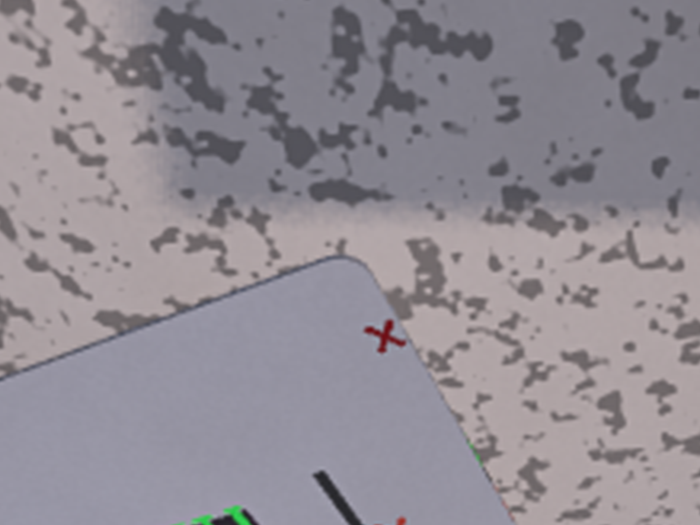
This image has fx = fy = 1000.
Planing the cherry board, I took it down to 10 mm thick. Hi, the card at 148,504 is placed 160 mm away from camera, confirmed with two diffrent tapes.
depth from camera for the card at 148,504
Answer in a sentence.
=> The depth of the card at 148,504 is 160 mm.
